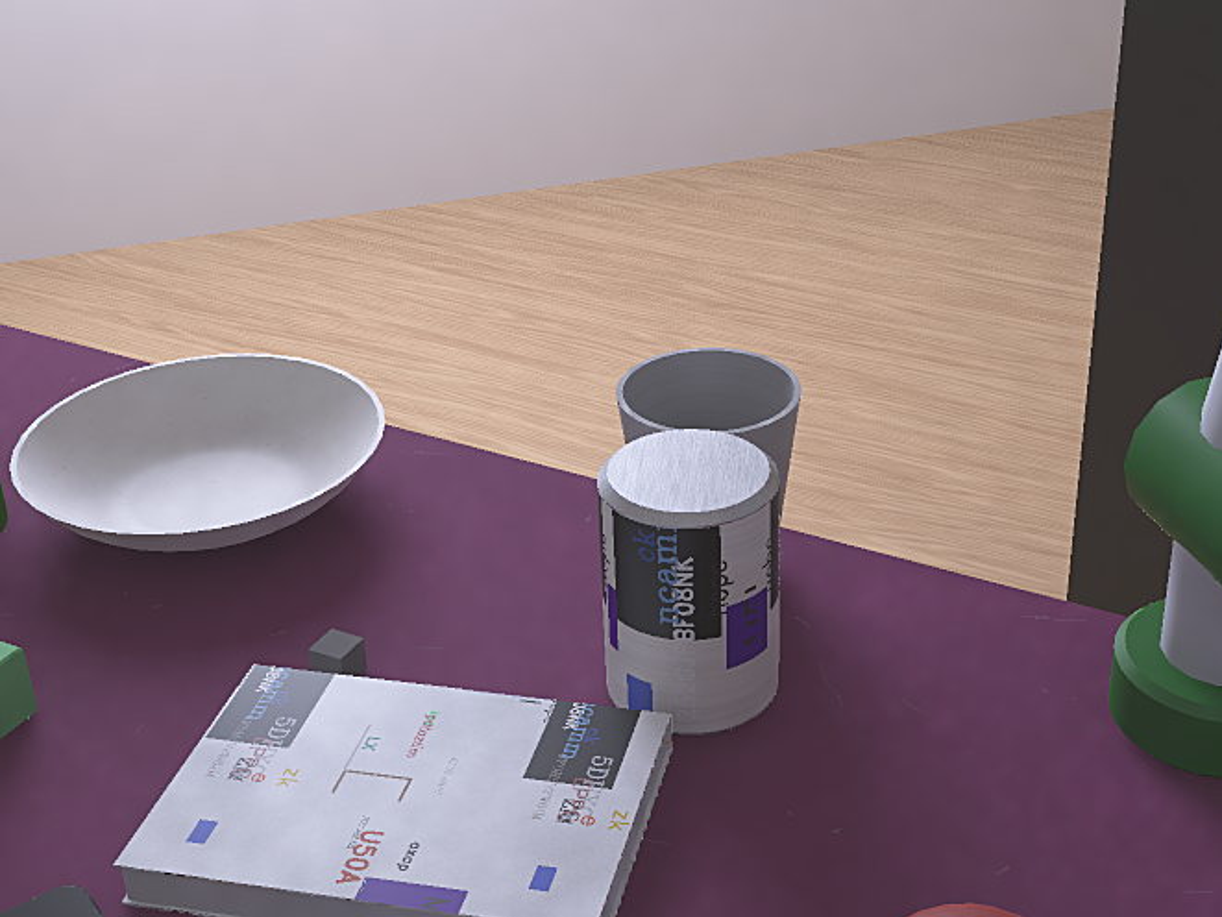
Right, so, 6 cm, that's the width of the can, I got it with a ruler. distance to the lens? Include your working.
Actual size = 6.0 cm (as stated)
Endpoints: (603, 582), (779, 582)
Size in pixels = 779 - 603 = 176 px
Focal length ≈ 1820 px
Depth = focal length · actual size / size in pixels = 1820 · 6.0 / 176 = 62.0 cm
